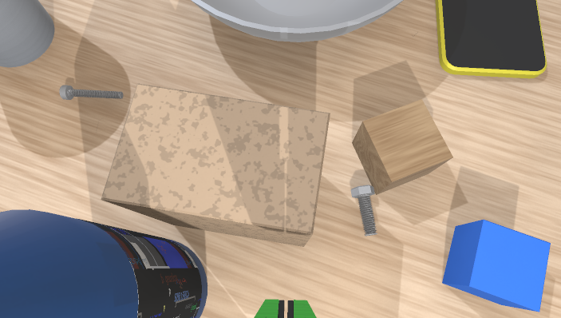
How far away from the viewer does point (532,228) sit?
about 22.1 cm

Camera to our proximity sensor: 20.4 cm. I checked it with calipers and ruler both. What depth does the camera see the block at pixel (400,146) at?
about 19.9 cm

